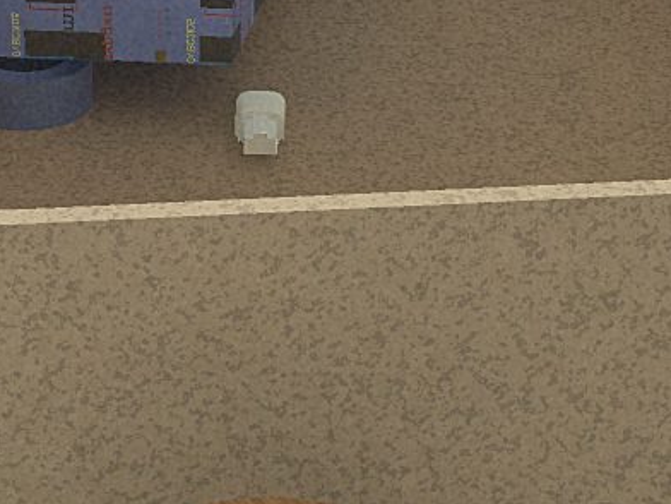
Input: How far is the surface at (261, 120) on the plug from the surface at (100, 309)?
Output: 40.5cm
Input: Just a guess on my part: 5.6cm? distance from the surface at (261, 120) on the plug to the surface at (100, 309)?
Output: 40.5cm
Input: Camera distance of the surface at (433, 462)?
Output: 109cm
